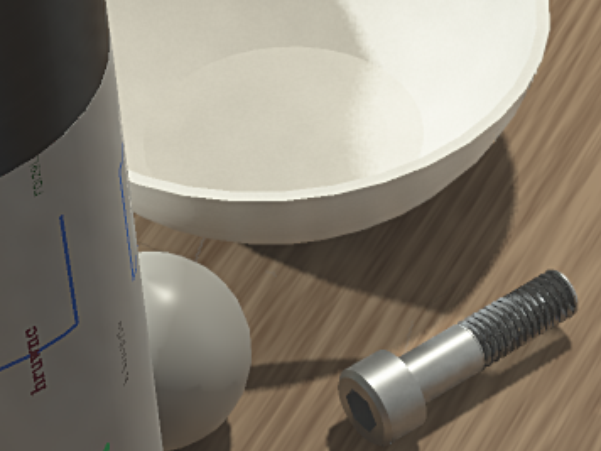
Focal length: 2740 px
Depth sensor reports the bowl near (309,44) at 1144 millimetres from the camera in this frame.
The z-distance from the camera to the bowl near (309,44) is 1144 millimetres.
